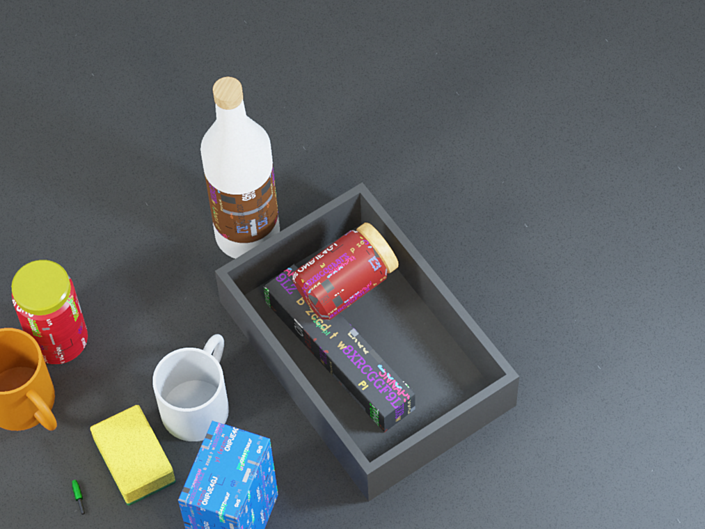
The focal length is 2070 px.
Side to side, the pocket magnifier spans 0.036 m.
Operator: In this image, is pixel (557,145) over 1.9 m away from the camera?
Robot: Yes
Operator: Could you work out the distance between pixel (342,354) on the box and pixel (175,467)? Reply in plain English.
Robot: 0.2 m or so.
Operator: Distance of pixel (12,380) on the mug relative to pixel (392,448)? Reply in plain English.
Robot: 0.4 m
